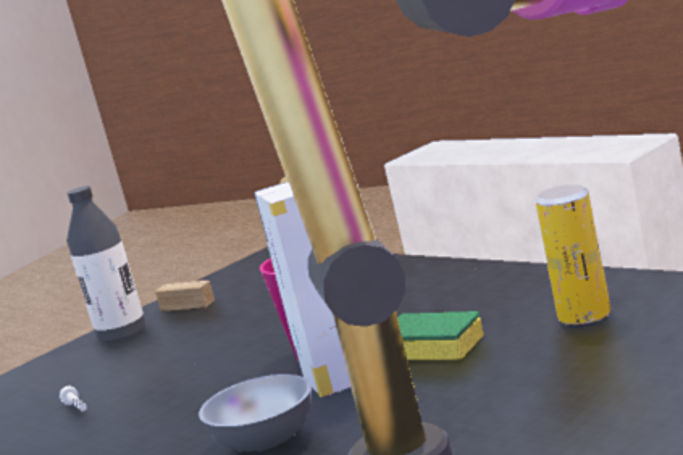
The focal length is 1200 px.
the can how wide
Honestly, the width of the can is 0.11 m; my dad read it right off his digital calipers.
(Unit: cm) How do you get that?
Physical span ≈ 11.0 cm, as given
No estimate is needed, so the answer is 11.0 cm.
